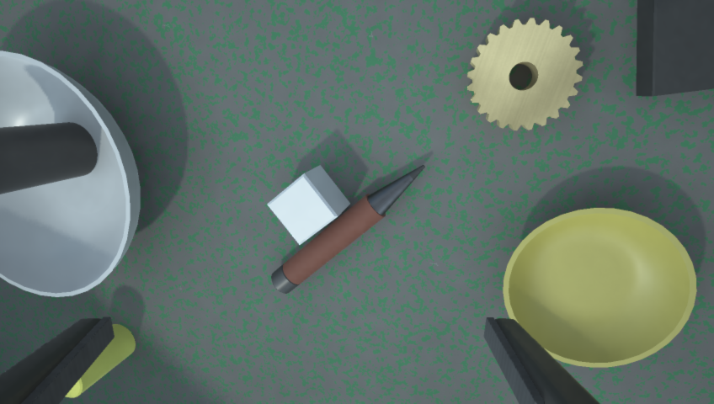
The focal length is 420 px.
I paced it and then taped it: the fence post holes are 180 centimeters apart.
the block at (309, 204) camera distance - 24.6 centimeters
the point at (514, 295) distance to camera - 24.5 centimeters
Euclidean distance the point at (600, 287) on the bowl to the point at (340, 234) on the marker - 15.8 centimeters
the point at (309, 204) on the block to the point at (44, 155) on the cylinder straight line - 17.5 centimeters
